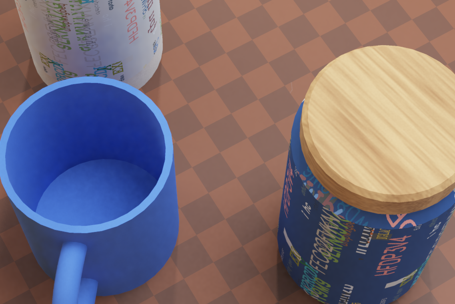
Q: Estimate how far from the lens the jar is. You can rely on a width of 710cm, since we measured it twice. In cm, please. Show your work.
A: 710cm can't be right, so I'll go by the picture.
True size ≈ 6.7 cm
Endpoints: (290, 136), (450, 217)
Size in the image = √((450 − 290)² + (217 − 136)²) = 179 px
Focal length ≈ 1030 px
Distance from the camera = focal length × true size ÷ size in the image = 1030 × 6.7 ÷ 179 = 38.6 cm
